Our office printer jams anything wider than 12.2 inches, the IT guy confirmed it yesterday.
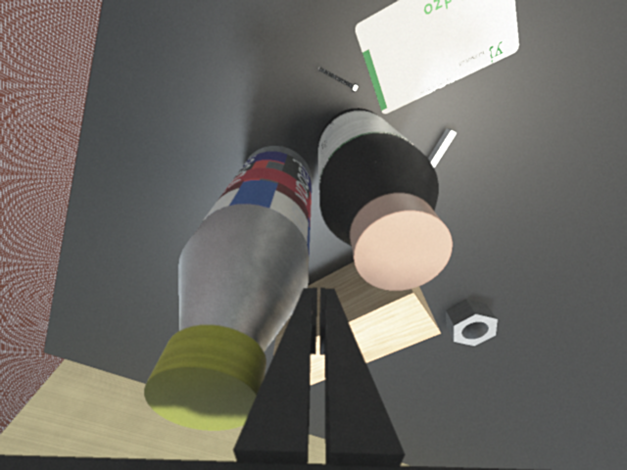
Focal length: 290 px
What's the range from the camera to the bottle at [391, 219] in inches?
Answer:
3.3 inches
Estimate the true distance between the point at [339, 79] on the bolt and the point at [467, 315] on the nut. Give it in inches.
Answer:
9.1 inches
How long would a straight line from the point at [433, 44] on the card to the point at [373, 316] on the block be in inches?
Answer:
7 inches
